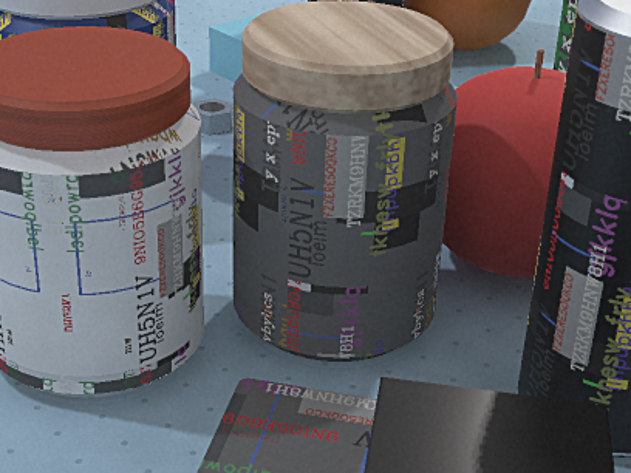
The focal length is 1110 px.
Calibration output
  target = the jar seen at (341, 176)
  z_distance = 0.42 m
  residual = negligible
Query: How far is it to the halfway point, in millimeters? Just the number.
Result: 210
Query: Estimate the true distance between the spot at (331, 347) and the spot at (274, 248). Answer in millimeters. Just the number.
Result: 49
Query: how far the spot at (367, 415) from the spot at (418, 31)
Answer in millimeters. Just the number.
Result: 153
